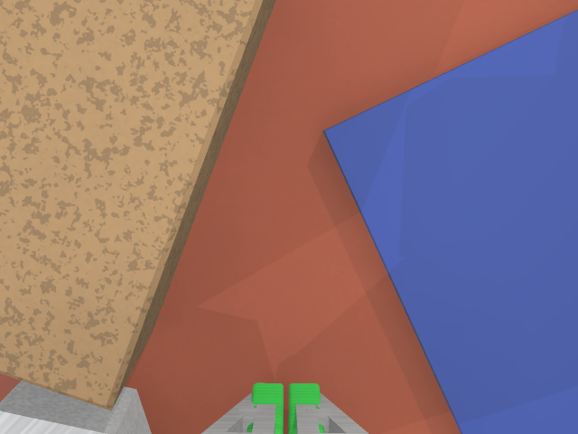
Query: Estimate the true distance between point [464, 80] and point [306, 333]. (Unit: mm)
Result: 52 millimeters
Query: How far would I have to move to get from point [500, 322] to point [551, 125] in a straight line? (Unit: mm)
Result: 35 millimeters
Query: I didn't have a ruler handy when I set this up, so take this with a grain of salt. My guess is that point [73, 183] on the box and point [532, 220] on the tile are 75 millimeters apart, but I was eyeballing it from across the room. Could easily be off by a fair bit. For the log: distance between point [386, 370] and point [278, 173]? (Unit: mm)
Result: 42 millimeters
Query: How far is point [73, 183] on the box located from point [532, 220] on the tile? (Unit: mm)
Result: 76 millimeters
